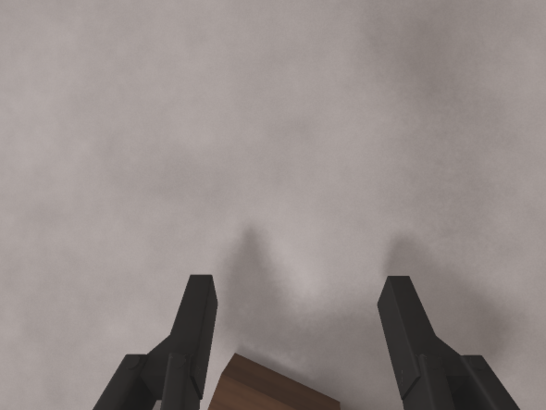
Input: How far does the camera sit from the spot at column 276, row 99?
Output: around 0.196m
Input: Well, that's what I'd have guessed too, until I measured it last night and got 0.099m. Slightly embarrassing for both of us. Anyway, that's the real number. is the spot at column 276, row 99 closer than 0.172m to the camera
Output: yes
